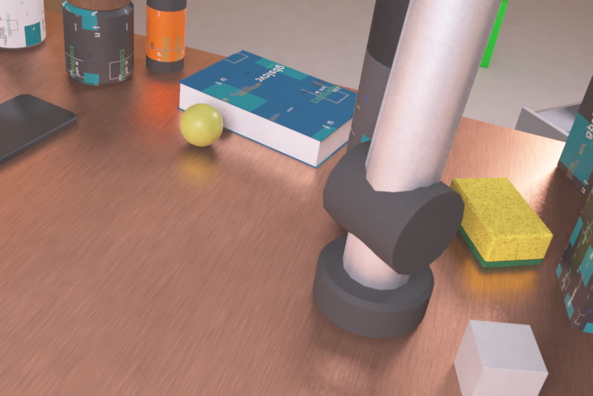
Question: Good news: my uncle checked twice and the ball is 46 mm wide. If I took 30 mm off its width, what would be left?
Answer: 16 mm.

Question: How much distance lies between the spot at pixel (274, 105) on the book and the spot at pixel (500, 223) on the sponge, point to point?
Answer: 293 mm.

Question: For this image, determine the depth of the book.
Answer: 831 mm.

